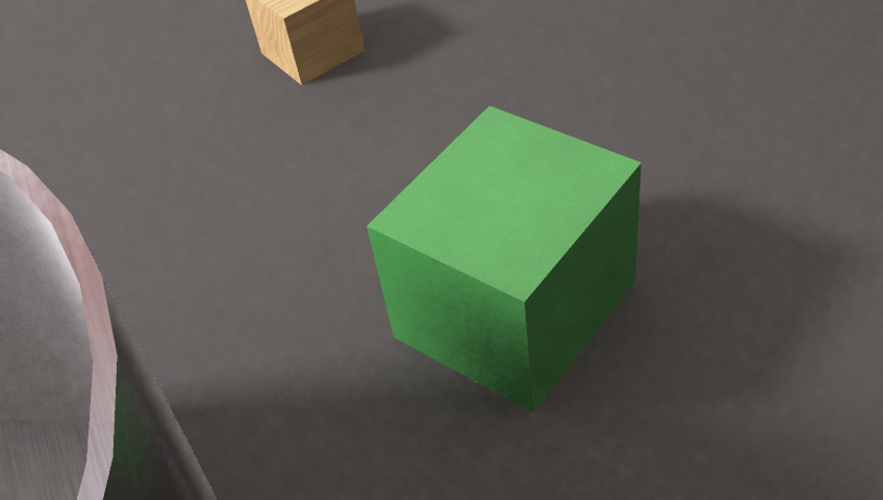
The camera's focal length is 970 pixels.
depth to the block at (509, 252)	0.199 m.
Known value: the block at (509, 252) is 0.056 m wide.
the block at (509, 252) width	0.056 m.
